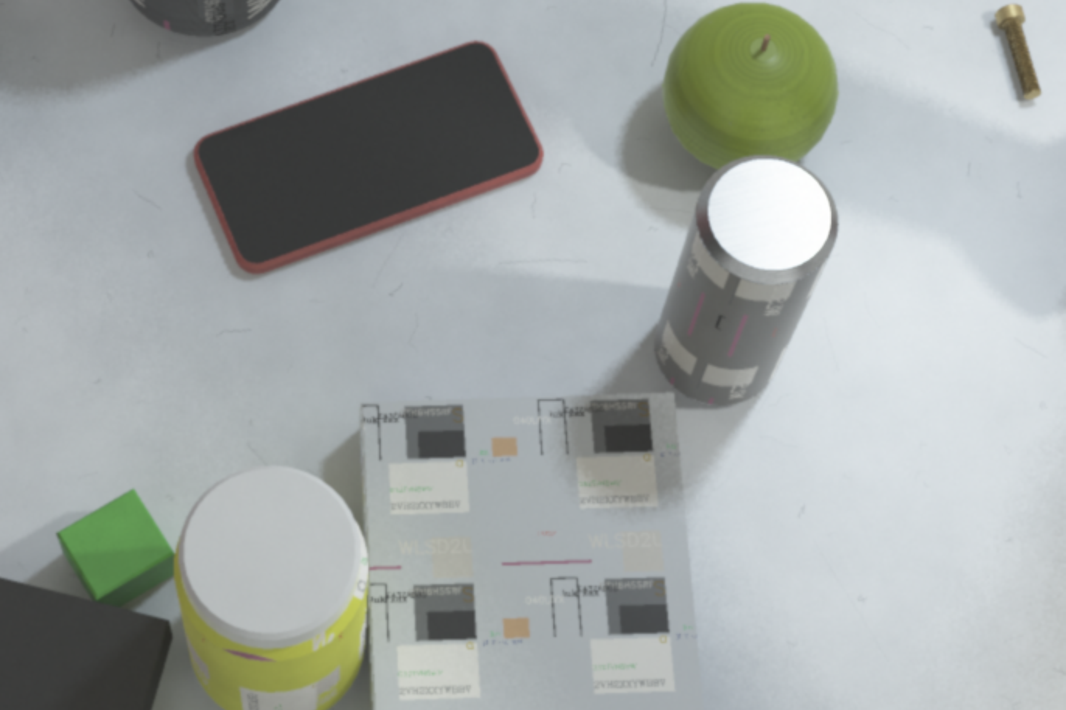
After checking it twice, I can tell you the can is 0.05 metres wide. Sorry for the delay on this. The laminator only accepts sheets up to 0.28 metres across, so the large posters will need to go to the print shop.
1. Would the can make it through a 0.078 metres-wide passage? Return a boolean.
True
